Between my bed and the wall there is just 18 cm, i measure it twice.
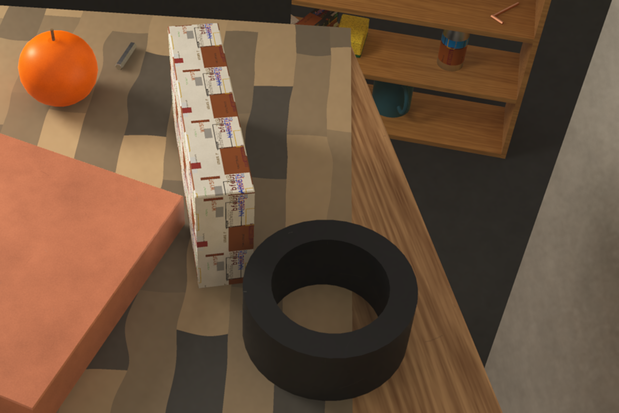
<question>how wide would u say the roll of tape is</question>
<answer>The width across the roll of tape works out to 11 cm.</answer>
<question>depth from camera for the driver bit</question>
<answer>The driver bit sits 81 cm from the camera.</answer>
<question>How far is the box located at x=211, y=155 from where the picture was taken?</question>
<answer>The box located at x=211, y=155 sits 61 cm from the camera.</answer>
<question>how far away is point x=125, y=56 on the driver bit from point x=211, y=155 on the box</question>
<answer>Straight-line distance, point x=211, y=155 on the box to point x=125, y=56 on the driver bit: 24 cm.</answer>
